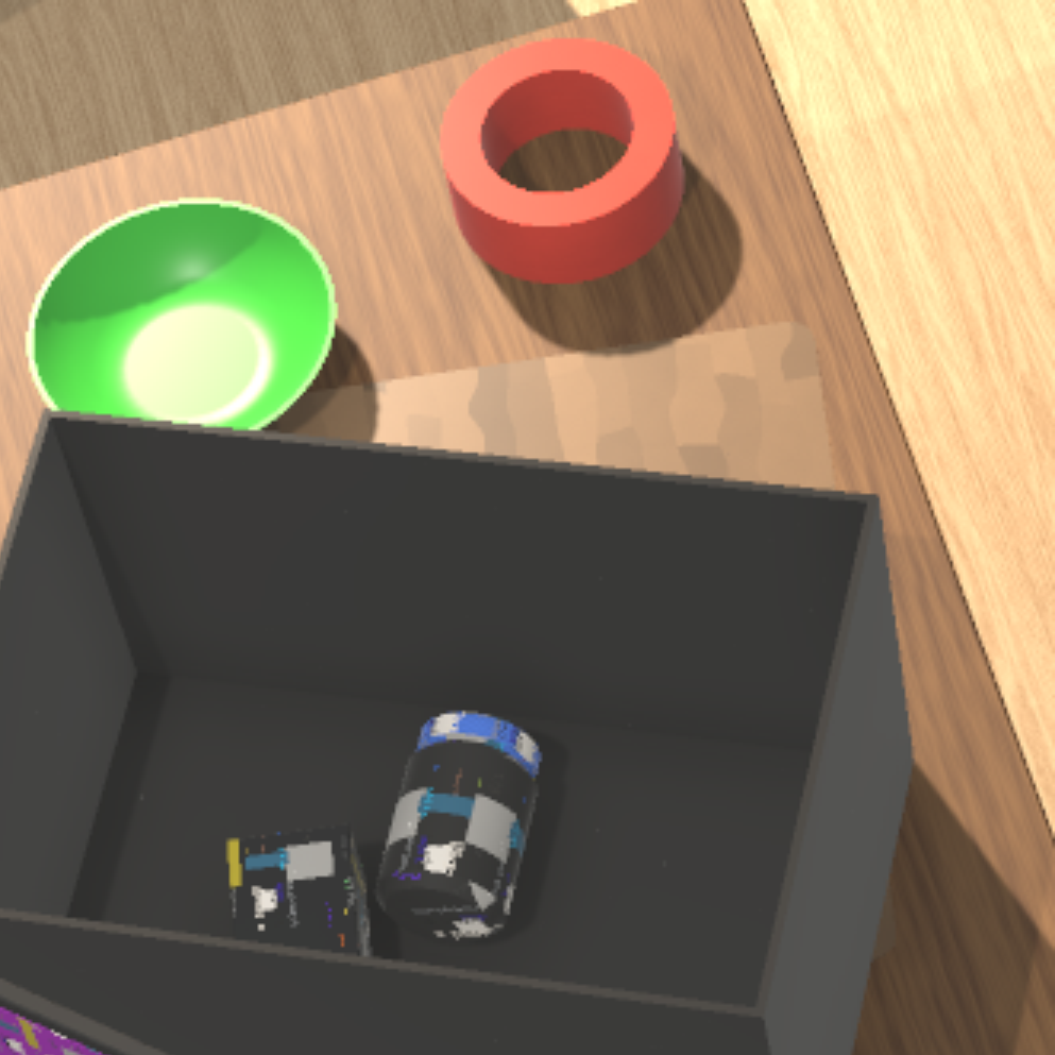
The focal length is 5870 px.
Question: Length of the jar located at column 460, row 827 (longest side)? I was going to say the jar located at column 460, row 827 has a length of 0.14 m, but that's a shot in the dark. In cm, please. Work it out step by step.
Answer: Distance ≈ 269.6 cm
Edges: (432, 939), (487, 716)
Span in the image = √((487 - 432)² + (939 - 716)²) = 230 px
Actual span = distance × span in the image / focal length = 269.6 × 230 / 5870 = 10.6 cm
